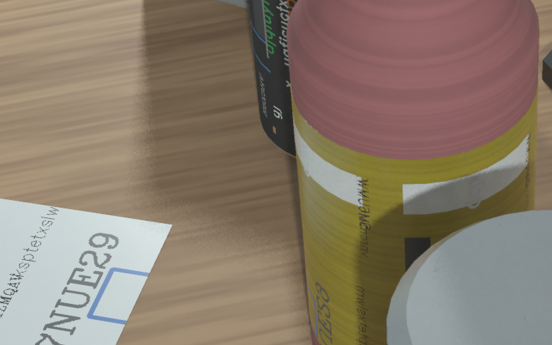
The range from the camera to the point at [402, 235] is 45.5 centimeters.
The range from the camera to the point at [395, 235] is 45.6 centimeters.
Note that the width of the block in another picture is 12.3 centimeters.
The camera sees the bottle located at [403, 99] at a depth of 42.7 centimeters.
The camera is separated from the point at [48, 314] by 54.3 centimeters.
